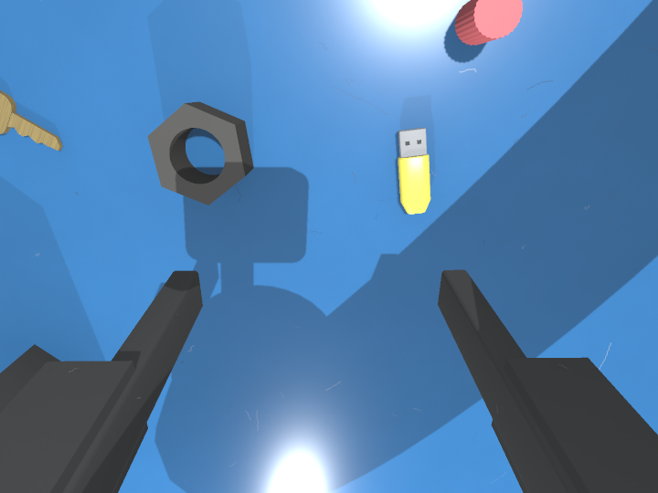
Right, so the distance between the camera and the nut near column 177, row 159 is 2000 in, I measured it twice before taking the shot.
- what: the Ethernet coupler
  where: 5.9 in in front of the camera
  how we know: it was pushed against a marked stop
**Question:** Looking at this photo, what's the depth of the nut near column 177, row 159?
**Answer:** That 2000 in doesn't fit this picture. I'd estimate 7.5 in.

